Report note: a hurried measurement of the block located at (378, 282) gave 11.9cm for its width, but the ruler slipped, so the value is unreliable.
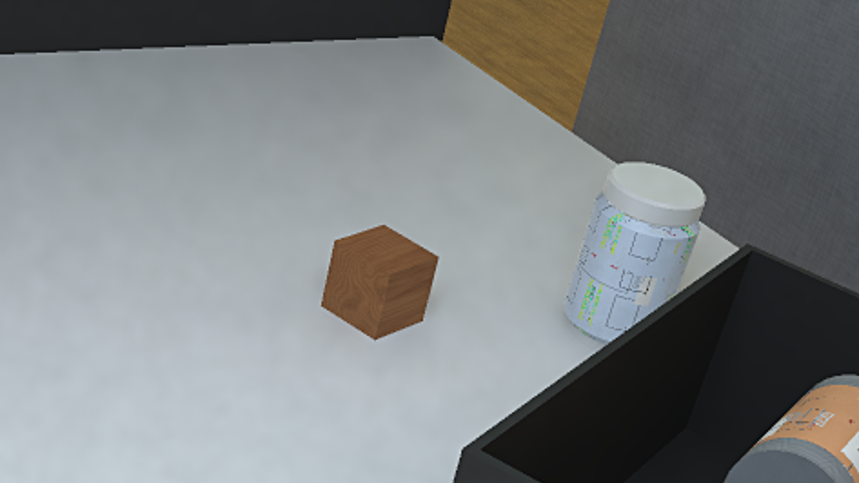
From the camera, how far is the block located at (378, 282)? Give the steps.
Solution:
Physical span ≈ 6.1 cm
Edges: (329, 269), (428, 294)
Span in pixels = √((428 − 329)² + (294 − 269)²) = 102 px
Focal length ≈ 1580 px
Depth = focal length × physical span ÷ span in pixels = 1580 × 6.1 ÷ 102 = 94.5 cm
